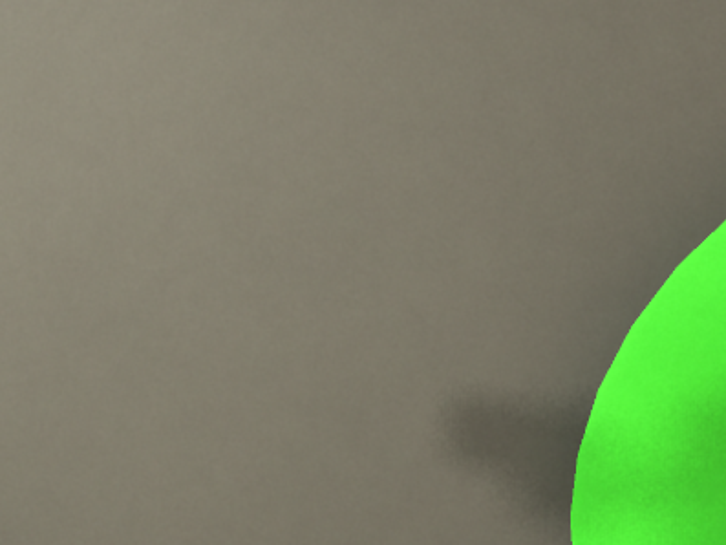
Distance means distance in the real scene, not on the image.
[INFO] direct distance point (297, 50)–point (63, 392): 11 cm
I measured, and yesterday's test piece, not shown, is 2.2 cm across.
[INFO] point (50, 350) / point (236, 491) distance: 6.3 cm
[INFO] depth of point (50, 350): 24 cm
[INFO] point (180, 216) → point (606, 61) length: 11.1 cm
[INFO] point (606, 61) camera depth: 21.5 cm
